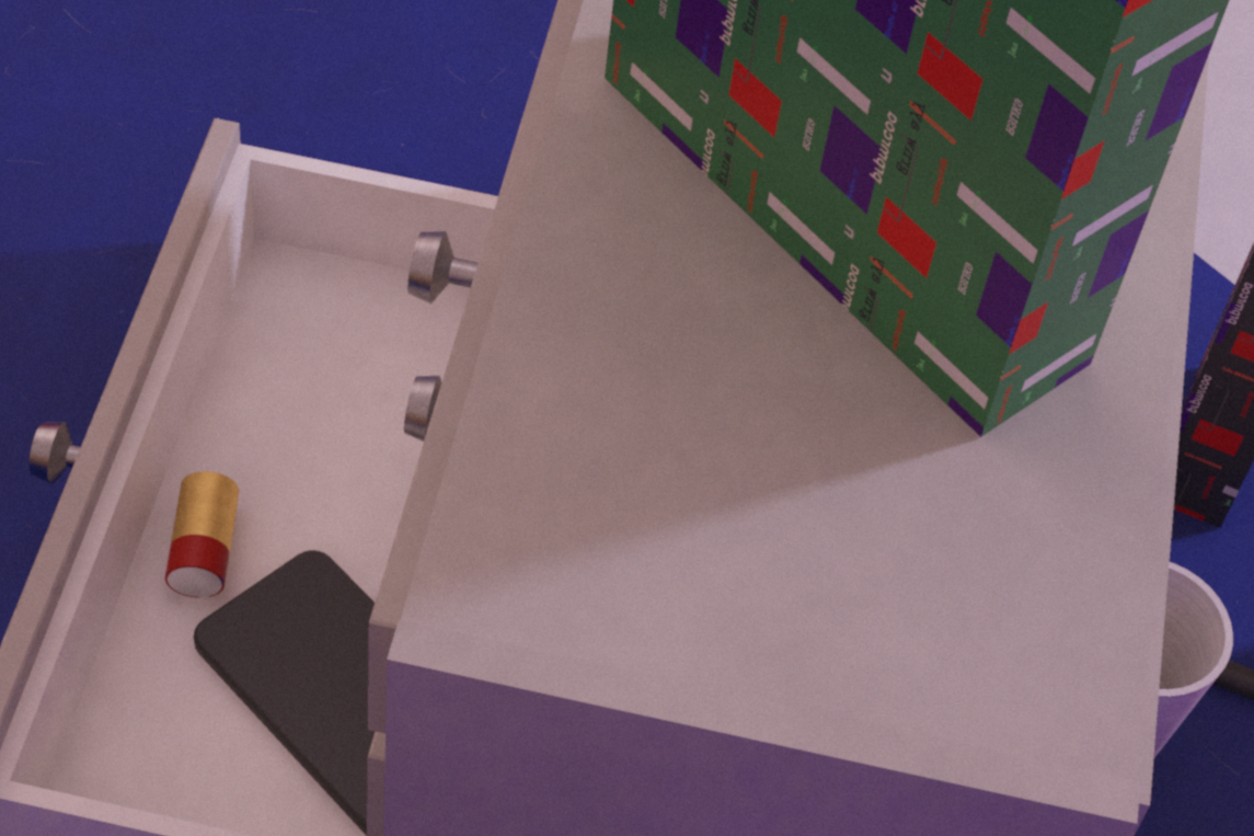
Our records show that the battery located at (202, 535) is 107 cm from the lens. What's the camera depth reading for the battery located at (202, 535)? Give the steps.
Depth ≈ 107.0 cm (given)
No estimate is needed, so the answer is 107.0 cm.
